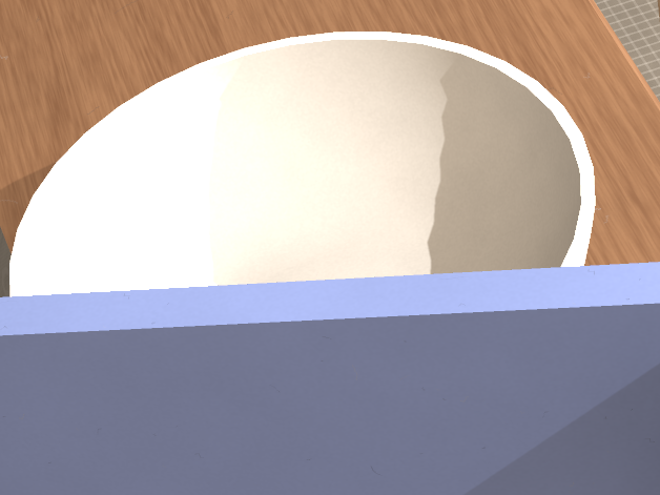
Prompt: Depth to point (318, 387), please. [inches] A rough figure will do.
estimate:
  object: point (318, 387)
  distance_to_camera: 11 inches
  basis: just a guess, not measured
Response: 14 inches.

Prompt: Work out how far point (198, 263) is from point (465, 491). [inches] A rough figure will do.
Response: That's roughly 7 inches.

